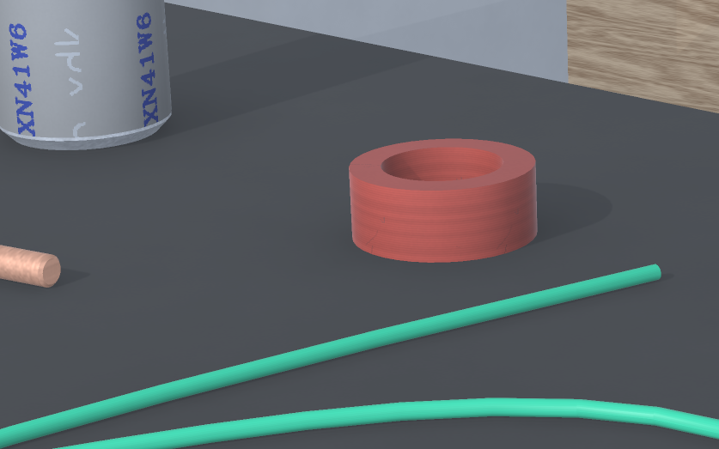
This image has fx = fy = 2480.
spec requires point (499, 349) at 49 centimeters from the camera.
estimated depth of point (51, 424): 52.6 centimeters
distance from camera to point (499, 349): 56.4 centimeters
